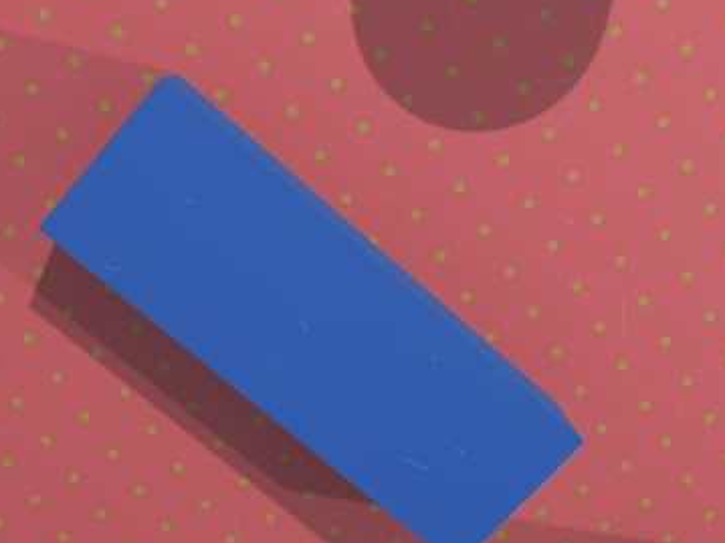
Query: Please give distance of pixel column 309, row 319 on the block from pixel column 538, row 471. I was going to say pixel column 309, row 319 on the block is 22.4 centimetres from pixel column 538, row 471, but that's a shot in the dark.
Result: 8.4 centimetres
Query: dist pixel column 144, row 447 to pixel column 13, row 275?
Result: 7.2 centimetres
